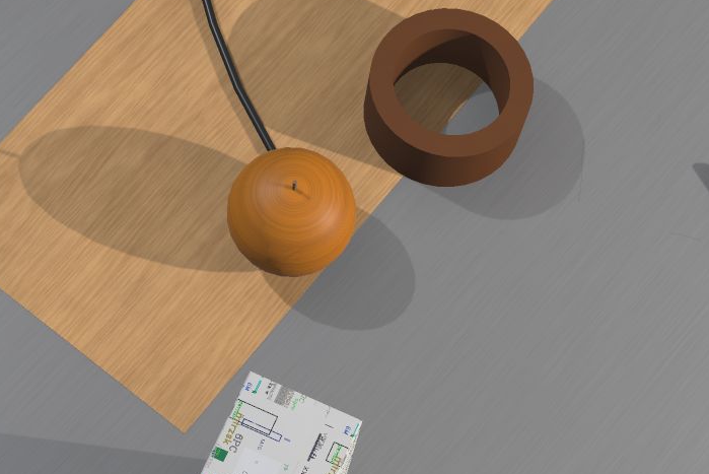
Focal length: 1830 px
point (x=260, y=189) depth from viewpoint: 111.9 cm
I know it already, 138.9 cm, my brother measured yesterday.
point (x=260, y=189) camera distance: 138.9 cm
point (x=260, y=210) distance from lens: 138.5 cm
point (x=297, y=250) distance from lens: 138.8 cm
